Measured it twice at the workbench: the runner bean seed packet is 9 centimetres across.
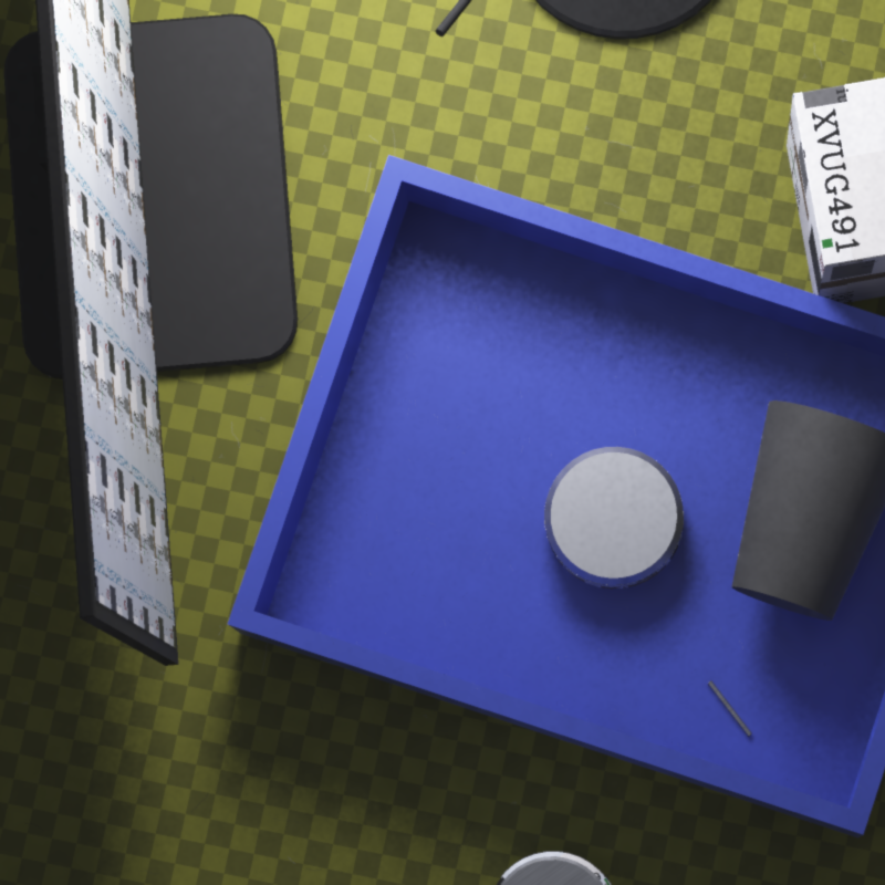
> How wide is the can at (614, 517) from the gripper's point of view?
8 centimetres.
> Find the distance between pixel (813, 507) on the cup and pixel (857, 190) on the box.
20 centimetres.
